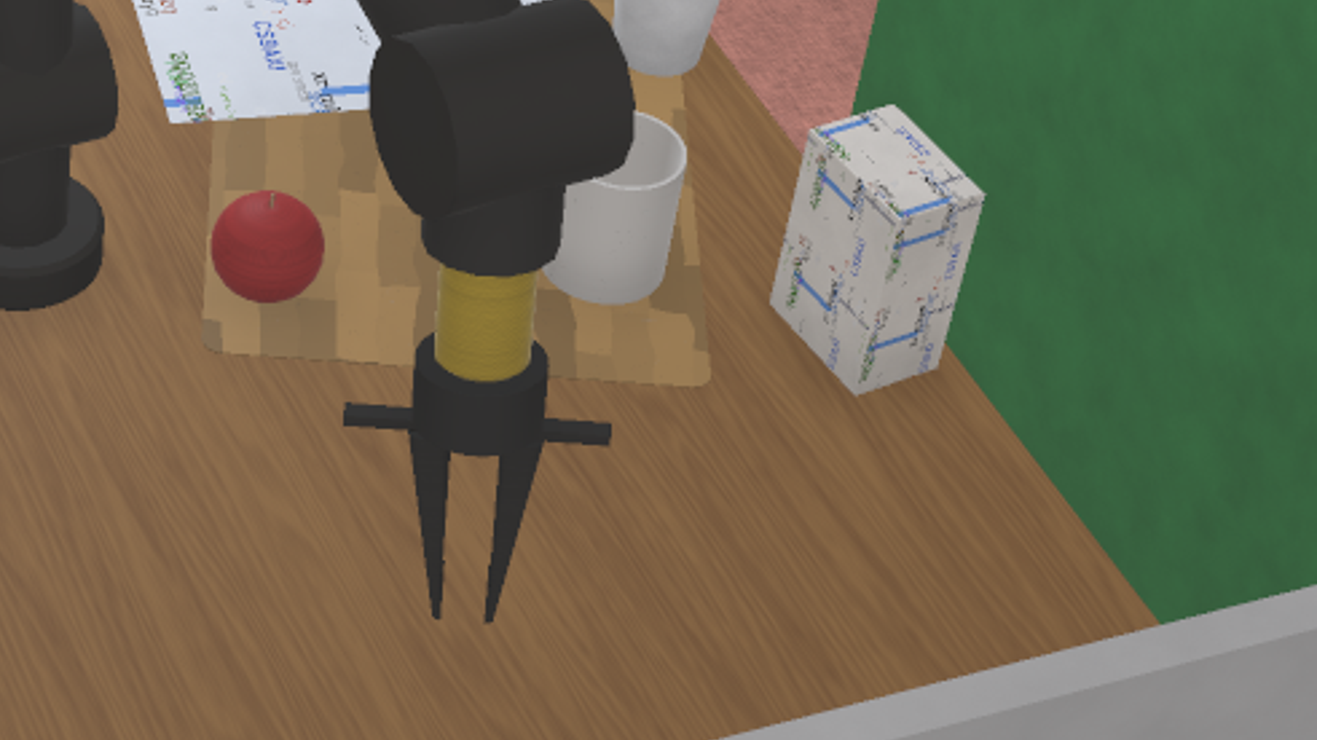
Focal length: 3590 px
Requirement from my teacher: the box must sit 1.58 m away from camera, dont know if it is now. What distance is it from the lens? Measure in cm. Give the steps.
True size: about 16.4 cm
Edges: (838, 377), (908, 121)
Size in pixels = sqrt((908 - 838)^2 + (377 - 121)^2) = 265 px
Depth = focal length * true size / size in pixels = 3590 * 16.4 / 265 = 222.2 cm
